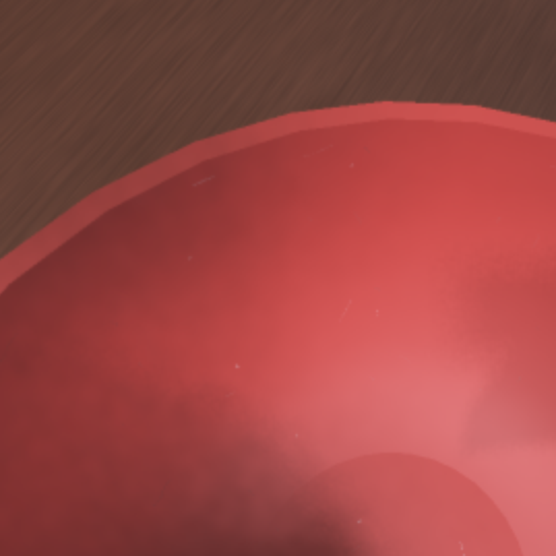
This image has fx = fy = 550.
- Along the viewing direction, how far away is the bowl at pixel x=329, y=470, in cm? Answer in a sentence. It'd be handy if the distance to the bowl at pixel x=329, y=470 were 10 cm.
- Measured from the camera, the bowl at pixel x=329, y=470 is 12.2 cm away.
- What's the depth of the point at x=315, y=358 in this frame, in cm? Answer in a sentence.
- The z-distance from the camera to the point at x=315, y=358 is 12.1 cm.
